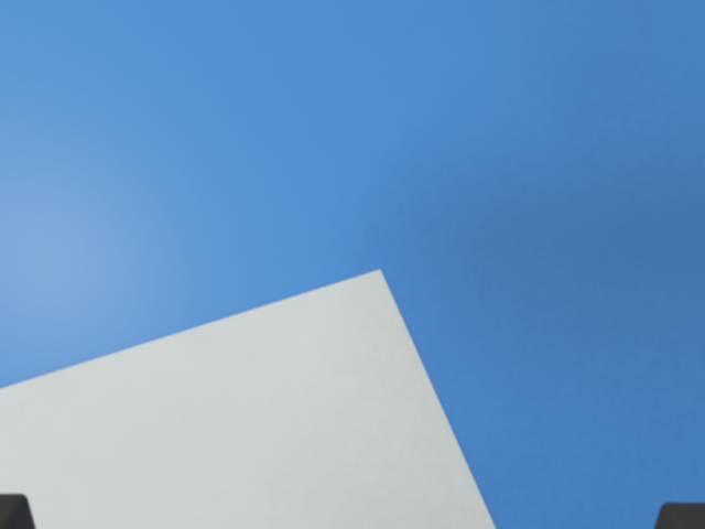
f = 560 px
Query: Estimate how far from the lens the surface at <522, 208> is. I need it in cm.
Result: Looks like 31 cm.
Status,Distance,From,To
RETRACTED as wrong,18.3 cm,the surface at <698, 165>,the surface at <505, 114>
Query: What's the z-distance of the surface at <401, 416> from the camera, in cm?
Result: Maybe 25.2 cm.
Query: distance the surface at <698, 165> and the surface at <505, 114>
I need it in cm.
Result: Somewhere around 12 cm.
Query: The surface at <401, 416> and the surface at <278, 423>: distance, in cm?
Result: Around 5.5 cm, point to point.
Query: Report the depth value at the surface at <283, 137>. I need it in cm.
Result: It's roughly 31.2 cm from the lens.
